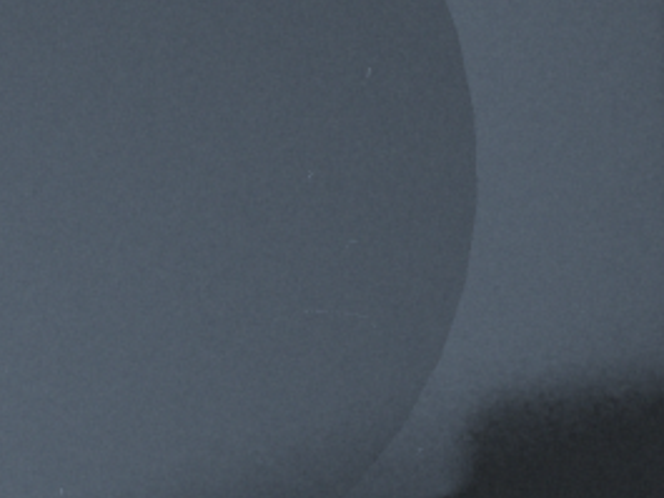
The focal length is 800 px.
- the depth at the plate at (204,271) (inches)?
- About 5.4 in.
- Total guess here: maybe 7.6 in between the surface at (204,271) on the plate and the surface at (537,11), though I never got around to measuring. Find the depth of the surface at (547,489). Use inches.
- About 4.9 in.
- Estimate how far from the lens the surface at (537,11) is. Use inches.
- About 4.9 in.
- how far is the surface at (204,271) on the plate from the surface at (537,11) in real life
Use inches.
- About 2.7 in.
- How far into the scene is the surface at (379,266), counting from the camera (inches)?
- About 5.3 in.
